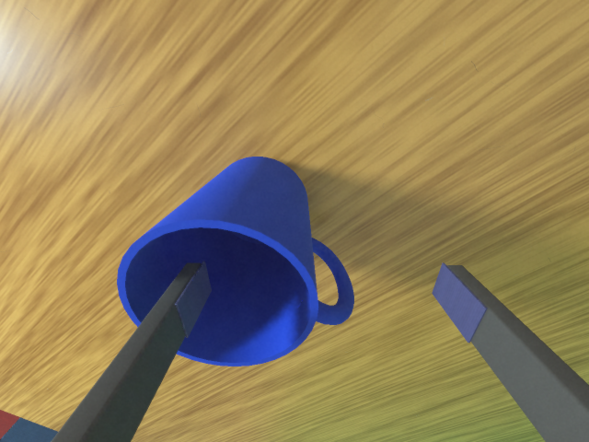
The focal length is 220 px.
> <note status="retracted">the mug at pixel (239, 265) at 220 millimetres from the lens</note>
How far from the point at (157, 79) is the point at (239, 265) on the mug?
About 140 millimetres.
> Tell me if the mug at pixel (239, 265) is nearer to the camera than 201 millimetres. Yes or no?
Yes.
